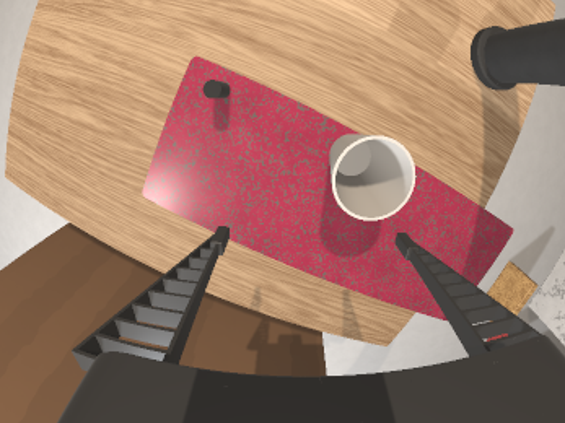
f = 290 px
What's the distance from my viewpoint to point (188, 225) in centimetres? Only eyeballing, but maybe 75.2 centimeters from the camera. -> 38.7
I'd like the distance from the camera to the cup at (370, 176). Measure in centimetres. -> 32.6
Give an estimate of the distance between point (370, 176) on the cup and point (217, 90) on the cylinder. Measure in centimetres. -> 19.7
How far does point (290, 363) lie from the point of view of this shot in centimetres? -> 64.8
